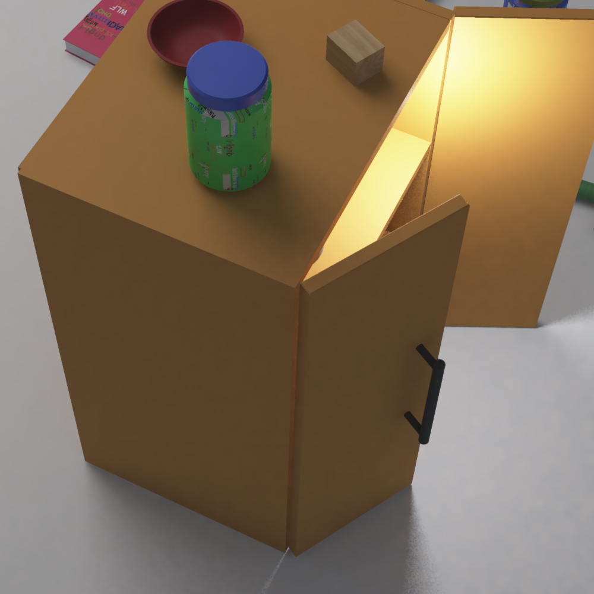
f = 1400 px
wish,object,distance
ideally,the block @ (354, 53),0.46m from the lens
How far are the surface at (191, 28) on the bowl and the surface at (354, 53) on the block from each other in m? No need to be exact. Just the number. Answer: 0.15
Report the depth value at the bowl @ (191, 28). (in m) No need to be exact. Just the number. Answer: 1.25
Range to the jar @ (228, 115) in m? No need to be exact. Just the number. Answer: 1.07
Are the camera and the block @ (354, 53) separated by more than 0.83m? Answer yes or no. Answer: yes
